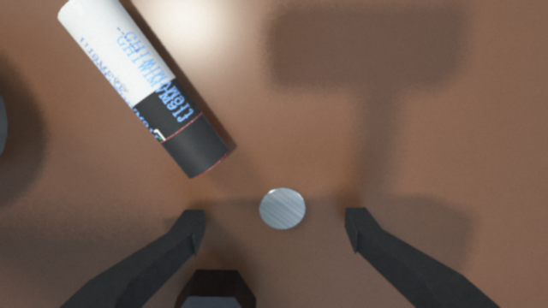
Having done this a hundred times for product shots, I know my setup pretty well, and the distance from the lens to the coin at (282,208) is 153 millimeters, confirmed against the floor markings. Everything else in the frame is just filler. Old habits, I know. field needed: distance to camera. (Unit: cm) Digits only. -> 15.3
